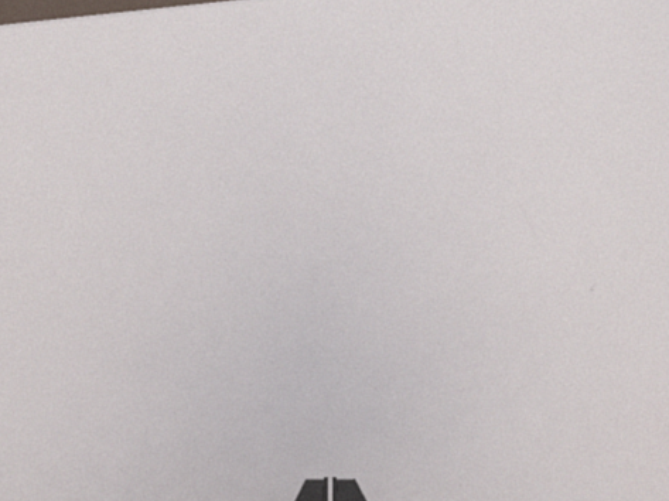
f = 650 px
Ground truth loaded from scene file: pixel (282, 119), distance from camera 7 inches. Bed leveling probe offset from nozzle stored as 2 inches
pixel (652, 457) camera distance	7 inches
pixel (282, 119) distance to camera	7 inches
